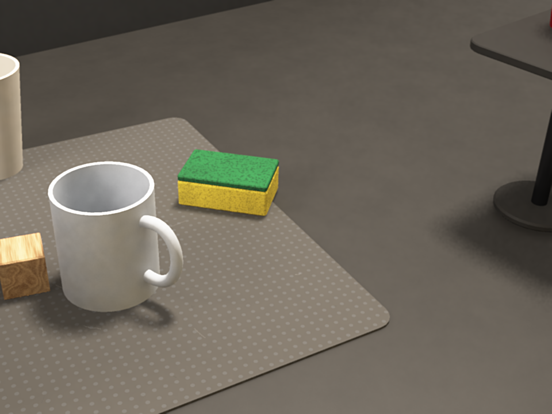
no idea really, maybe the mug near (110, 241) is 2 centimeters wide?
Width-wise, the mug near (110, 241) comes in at 10 centimeters.
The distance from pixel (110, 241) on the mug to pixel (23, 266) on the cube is 9 centimeters.
